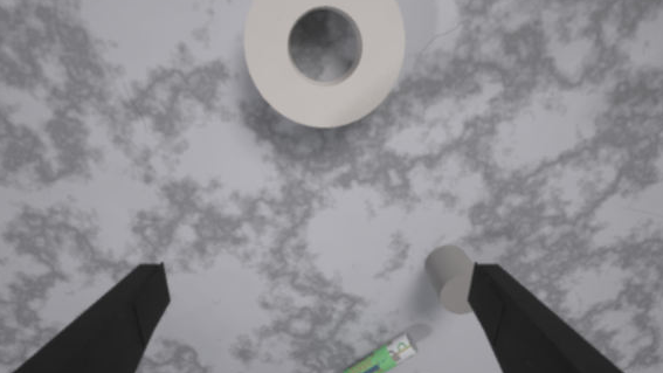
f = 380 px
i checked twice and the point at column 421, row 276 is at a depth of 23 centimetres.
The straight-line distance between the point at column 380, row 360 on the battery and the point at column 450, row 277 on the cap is 8.1 centimetres.
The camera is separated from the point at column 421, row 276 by 23 centimetres.
